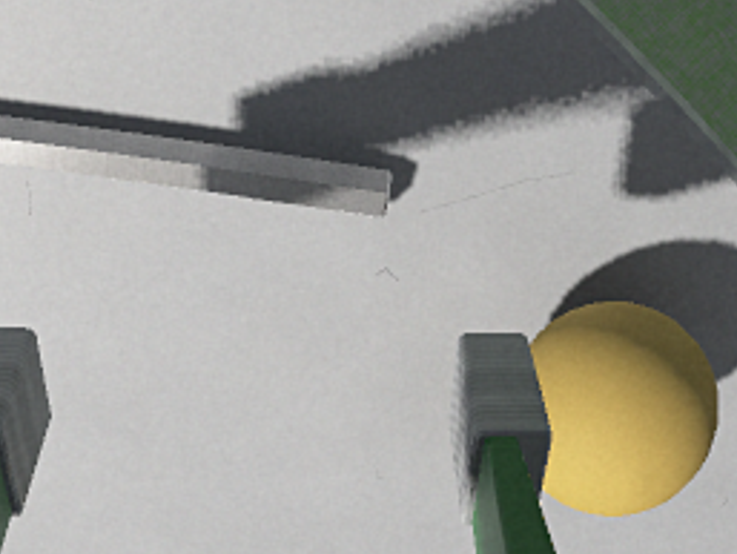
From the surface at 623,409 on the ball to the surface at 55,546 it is 6 inches.
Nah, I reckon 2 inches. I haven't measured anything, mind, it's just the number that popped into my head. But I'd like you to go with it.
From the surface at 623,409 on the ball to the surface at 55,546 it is 6 inches.
